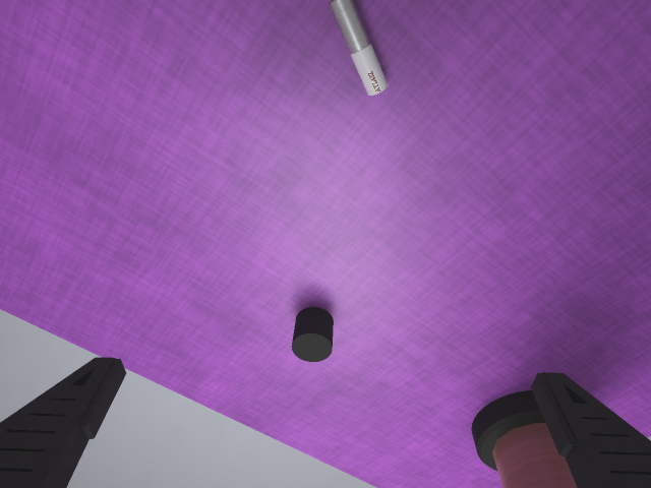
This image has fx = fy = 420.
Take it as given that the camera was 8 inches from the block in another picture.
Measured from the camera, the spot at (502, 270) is 10.5 inches away.
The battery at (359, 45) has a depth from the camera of 7.5 inches.
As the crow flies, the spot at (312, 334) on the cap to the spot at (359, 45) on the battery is 6.6 inches.
